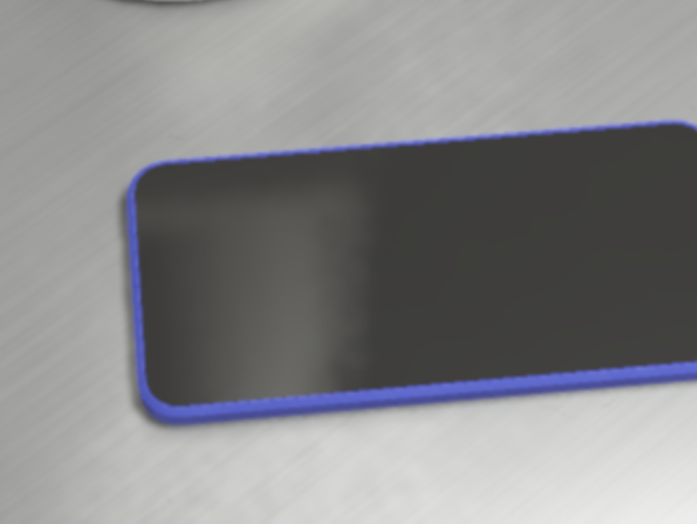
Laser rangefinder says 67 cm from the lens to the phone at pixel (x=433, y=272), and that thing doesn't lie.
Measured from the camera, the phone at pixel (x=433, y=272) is 67 cm away.
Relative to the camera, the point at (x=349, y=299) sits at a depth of 66.6 cm.
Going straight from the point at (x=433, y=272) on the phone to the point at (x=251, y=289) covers 5 cm.
